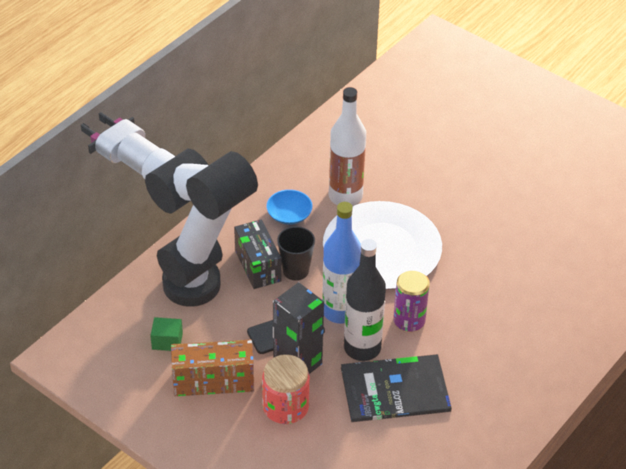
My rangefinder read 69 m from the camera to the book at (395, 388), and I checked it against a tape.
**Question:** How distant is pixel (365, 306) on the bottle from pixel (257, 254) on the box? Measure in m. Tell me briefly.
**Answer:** About 0.32 m apart.

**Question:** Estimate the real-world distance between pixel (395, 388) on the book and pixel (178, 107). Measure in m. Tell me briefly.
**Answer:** roughly 0.85 m

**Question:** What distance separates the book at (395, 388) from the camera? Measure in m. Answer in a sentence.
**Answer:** I think there's been a mix-up: it looks like 2.87 m, not 69 m.

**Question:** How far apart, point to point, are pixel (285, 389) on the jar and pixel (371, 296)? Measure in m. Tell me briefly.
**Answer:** About 0.24 m apart.

